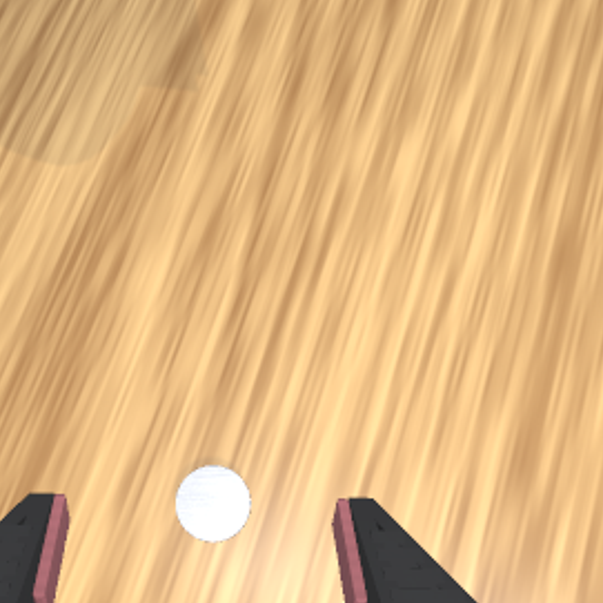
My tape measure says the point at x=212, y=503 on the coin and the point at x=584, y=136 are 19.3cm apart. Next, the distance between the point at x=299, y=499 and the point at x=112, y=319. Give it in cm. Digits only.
9.4
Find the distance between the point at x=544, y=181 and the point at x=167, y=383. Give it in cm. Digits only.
15.7
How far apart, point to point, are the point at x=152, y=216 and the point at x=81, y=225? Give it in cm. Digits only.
2.8
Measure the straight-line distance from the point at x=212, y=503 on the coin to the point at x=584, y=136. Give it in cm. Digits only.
19.3
